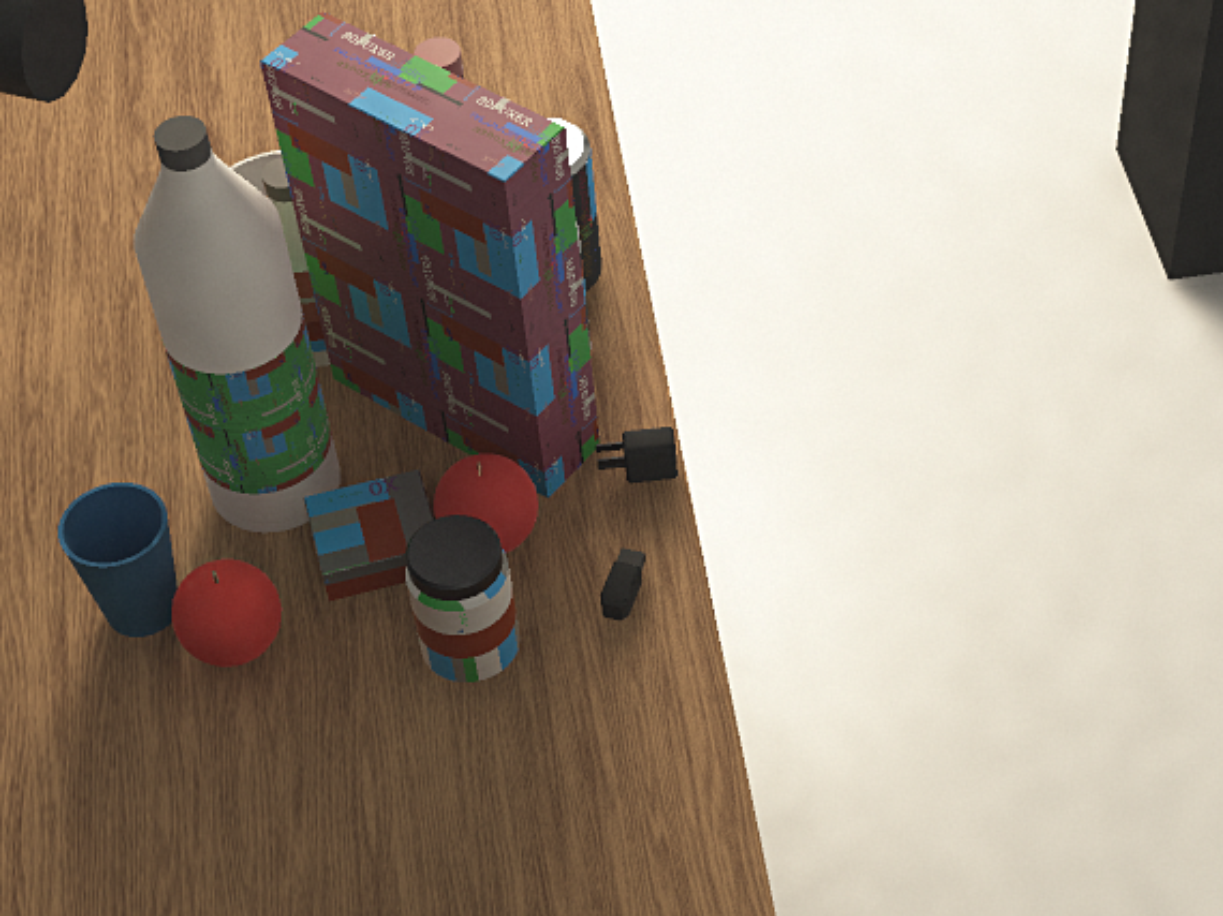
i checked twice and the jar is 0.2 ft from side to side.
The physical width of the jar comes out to 0.2 ft.
